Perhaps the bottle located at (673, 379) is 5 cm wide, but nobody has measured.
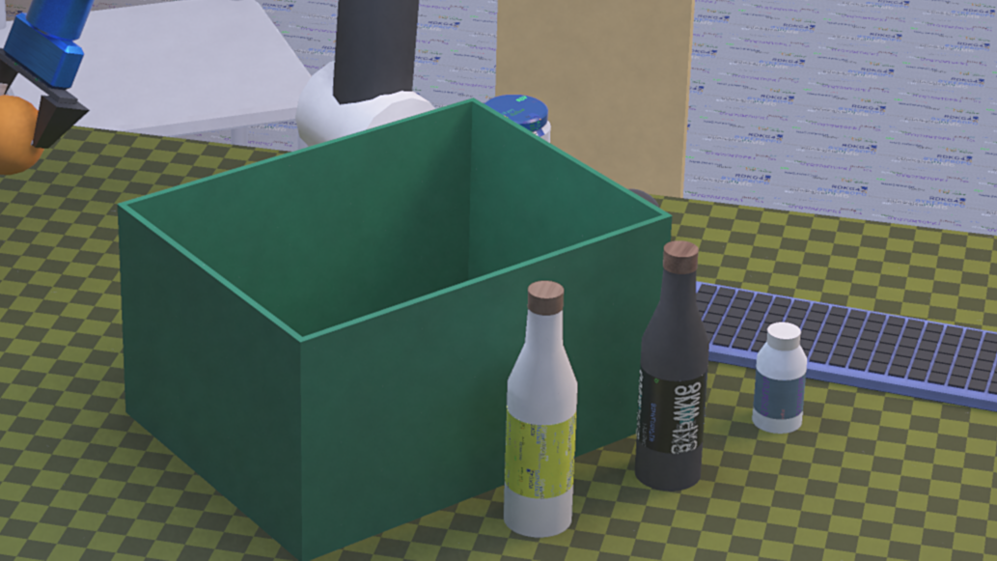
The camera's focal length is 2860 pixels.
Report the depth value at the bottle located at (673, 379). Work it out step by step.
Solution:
Real size ≈ 5.9 cm
Edges: (640, 363), (707, 368)
Apparent size = √((707 − 640)² + (368 − 363)²) = 67 px
Depth = focal length × real size / apparent size = 2860 × 5.9 / 67 = 251.9 cm
